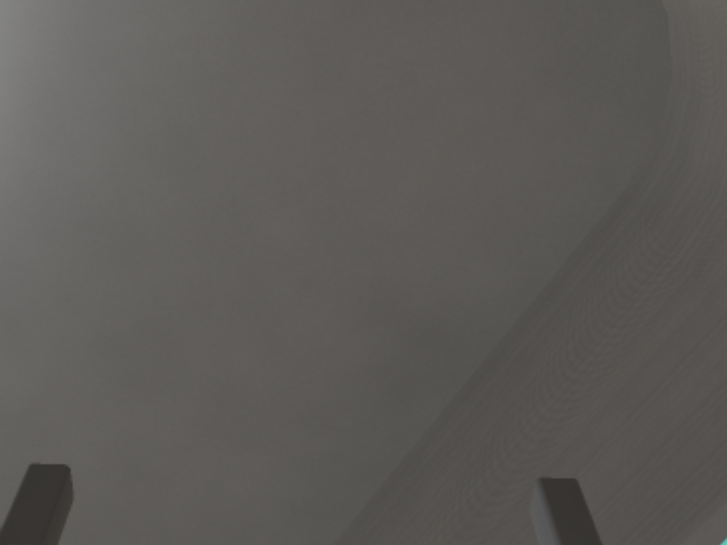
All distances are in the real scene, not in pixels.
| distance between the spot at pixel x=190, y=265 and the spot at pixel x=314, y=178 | 35 millimeters |
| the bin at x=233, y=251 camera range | 200 millimeters |
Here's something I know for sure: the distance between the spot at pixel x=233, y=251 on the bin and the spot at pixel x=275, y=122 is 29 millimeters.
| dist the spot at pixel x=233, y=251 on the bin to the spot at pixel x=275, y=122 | 29 millimeters |
